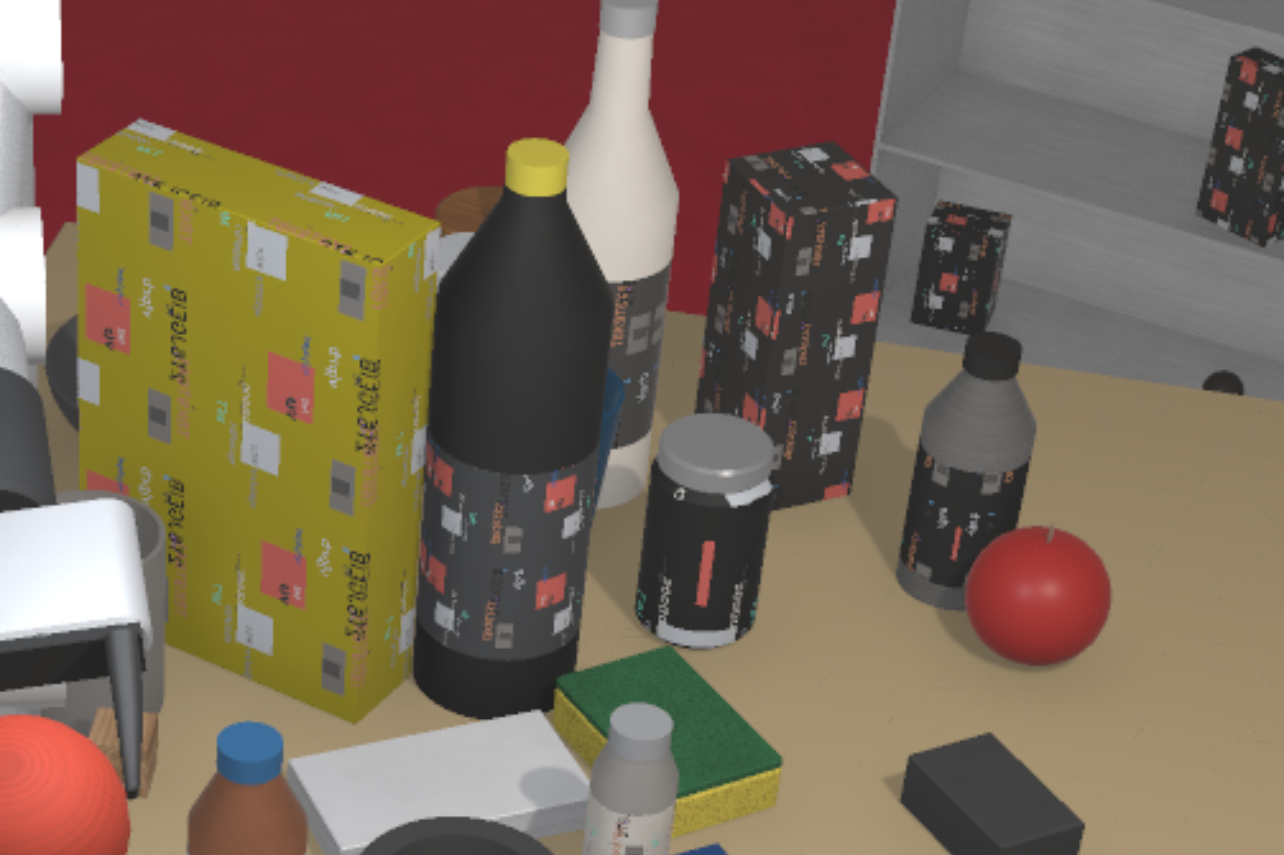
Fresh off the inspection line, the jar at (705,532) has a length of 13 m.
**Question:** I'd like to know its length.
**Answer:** That 13 m doesn't fit this picture. I'd estimate 13 centimeters.

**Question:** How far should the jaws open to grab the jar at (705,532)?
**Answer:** 6 centimeters

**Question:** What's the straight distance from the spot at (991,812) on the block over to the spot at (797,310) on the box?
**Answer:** 34 centimeters

